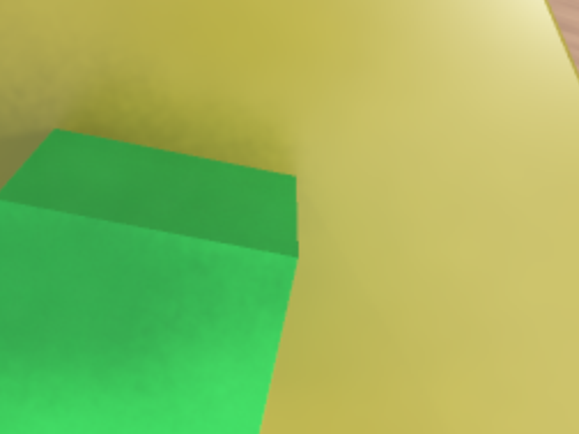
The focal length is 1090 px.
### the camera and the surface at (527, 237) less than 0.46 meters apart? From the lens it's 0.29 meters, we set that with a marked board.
Yes.

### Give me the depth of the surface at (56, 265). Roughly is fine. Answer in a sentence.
That's 0.22 meters.

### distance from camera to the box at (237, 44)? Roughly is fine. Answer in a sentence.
The depth is 0.27 meters.

